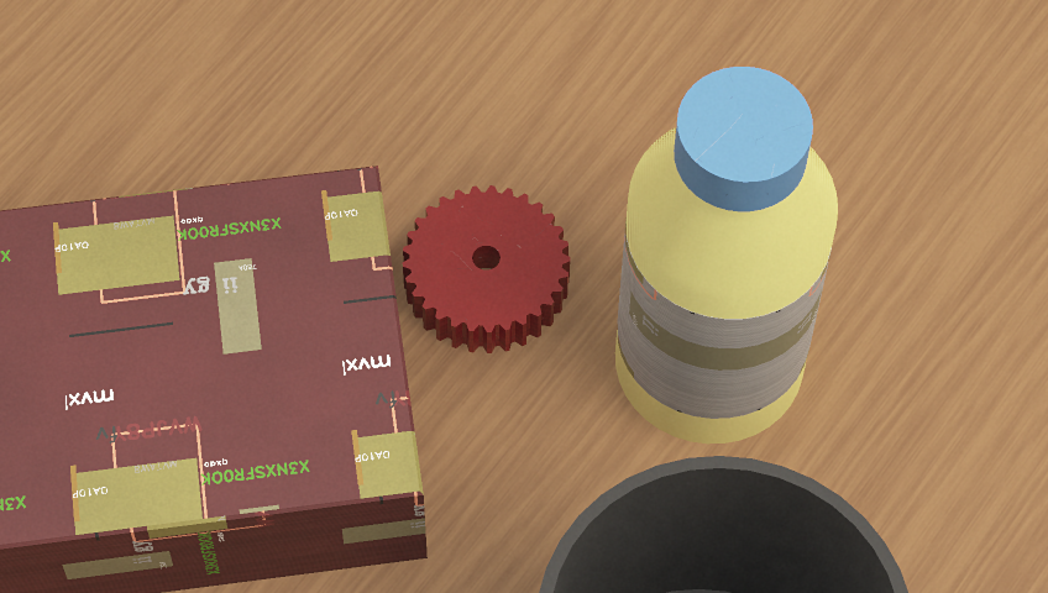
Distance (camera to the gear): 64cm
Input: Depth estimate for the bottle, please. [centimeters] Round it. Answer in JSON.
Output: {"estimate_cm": 56}
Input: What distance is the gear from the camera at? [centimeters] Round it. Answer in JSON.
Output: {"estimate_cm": 64}
